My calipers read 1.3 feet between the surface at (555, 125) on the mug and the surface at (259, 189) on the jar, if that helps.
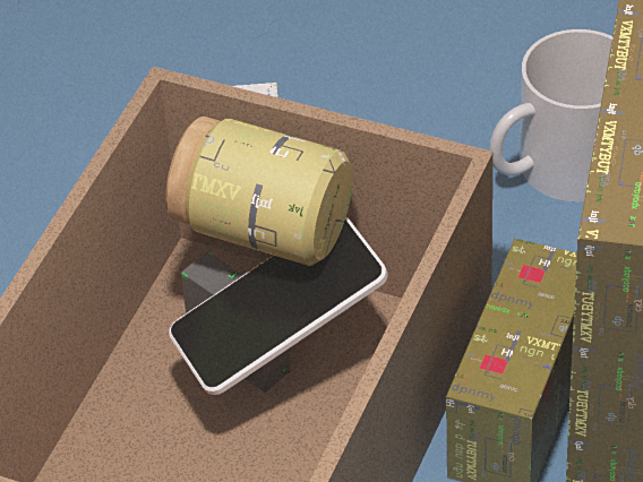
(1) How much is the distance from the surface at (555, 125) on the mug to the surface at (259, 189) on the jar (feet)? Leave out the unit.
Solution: 1.3
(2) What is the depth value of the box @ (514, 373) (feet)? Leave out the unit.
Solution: 7.3
